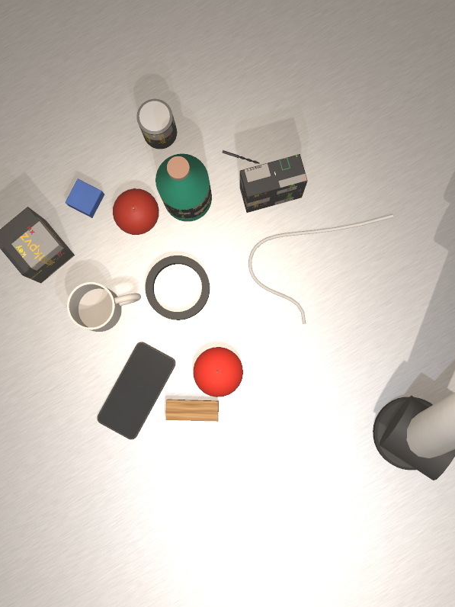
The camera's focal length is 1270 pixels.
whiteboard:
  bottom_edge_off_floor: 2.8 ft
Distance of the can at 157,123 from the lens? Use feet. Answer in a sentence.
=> It's about 6.1 ft away.
